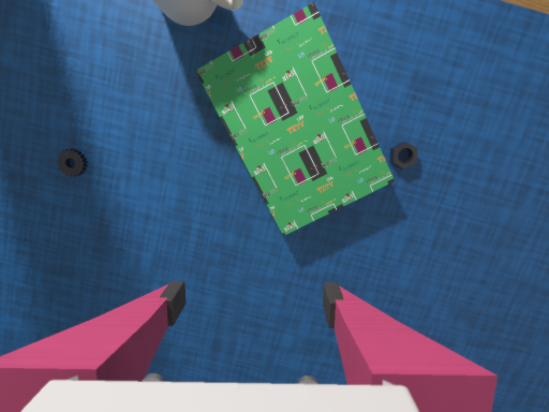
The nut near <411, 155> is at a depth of 14.3 inches.
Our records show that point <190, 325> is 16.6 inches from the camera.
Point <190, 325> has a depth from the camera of 16.6 inches.
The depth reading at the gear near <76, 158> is 14.7 inches.
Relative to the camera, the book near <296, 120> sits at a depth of 13.1 inches.
